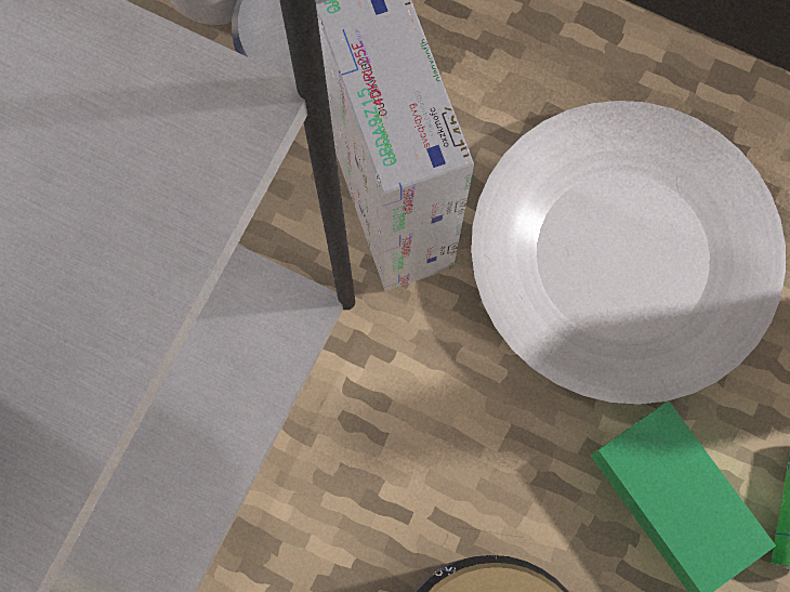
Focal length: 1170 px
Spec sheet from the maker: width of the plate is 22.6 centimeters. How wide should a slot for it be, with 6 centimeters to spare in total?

That comes to 28.6 centimeters.

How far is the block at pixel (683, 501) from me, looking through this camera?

The range from the camera to the block at pixel (683, 501) is 79.9 centimeters.

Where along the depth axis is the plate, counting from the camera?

The range from the camera to the plate is 86.7 centimeters.

